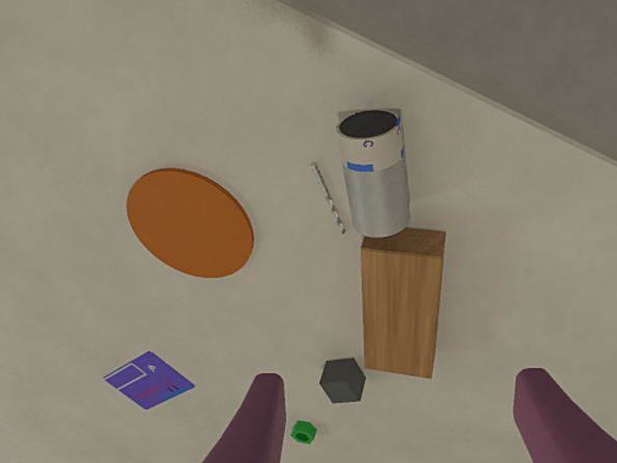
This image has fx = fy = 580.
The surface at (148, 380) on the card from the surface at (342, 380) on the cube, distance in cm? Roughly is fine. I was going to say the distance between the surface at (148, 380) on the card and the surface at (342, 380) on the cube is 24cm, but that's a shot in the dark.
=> ~21cm
